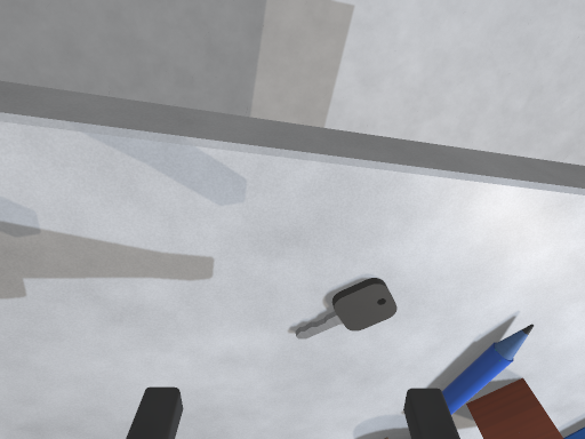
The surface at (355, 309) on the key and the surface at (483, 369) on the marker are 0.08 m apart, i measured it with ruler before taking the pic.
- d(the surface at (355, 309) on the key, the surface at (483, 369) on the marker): 0.08 m
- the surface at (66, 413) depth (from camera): 0.18 m
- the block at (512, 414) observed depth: 0.21 m
